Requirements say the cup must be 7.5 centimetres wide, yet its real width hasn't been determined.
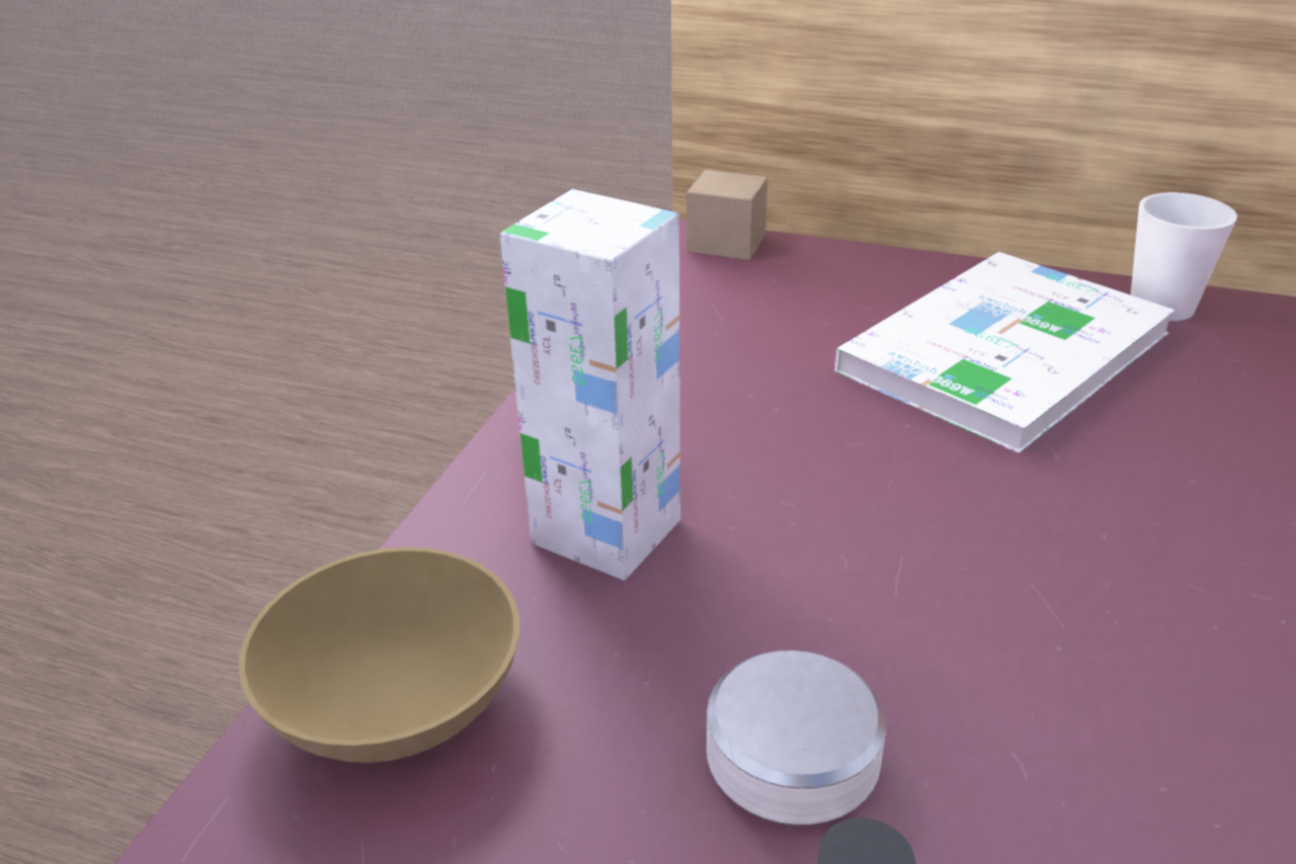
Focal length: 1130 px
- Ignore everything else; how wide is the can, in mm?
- 82 millimetres
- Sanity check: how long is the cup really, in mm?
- 95 millimetres
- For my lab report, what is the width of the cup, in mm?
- 64 millimetres
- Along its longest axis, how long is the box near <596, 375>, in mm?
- 219 millimetres
